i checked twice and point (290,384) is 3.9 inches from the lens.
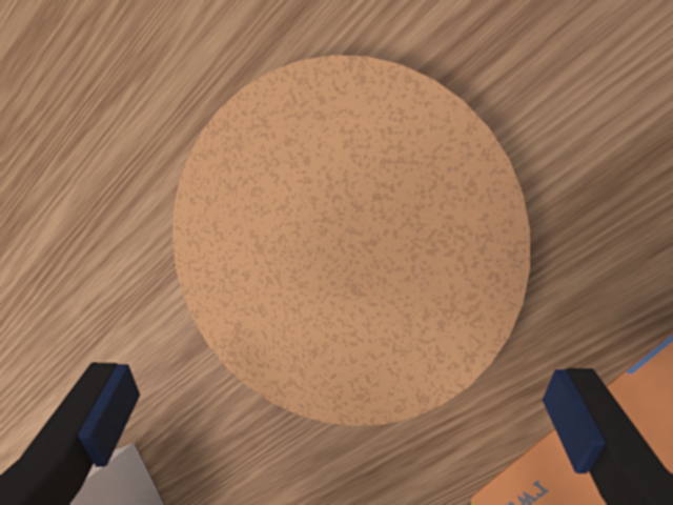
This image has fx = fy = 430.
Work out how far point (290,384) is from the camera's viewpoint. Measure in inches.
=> 3.9 inches
